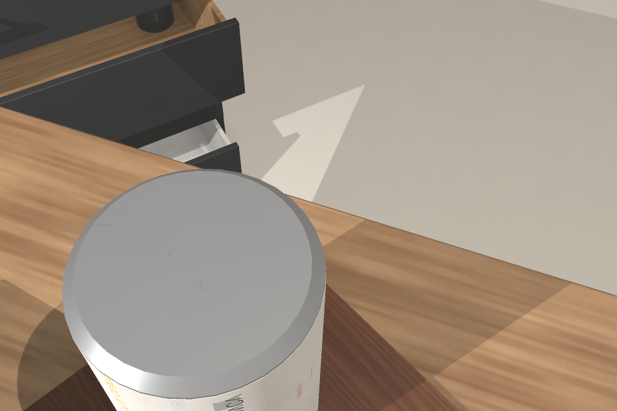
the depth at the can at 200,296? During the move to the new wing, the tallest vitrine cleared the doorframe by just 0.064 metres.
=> 0.191 metres
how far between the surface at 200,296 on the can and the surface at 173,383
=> 0.025 metres
